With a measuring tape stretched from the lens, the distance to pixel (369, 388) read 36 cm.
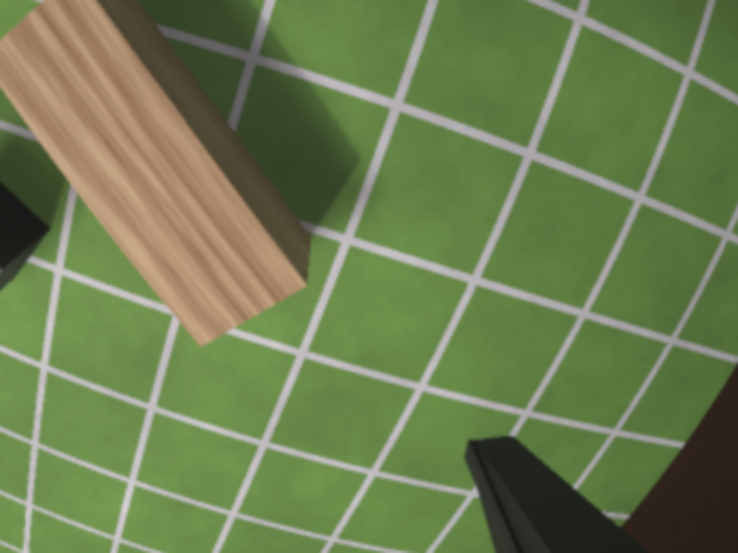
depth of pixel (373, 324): 34.1 cm
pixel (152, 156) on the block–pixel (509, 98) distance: 17.7 cm
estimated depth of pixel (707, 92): 29.6 cm
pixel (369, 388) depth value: 36 cm
